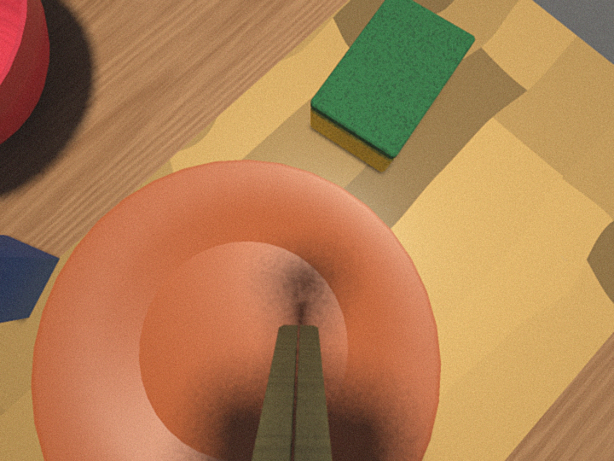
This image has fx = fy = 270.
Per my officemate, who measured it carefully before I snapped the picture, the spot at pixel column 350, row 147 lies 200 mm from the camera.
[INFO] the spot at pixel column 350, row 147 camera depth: 200 mm
